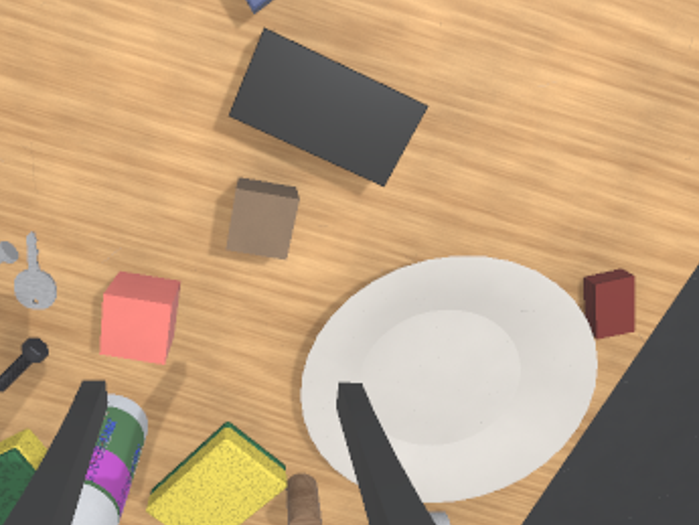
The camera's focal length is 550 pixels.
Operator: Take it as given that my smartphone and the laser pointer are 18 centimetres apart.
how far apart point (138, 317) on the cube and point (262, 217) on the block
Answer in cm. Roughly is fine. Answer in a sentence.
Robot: I get 9 centimetres.
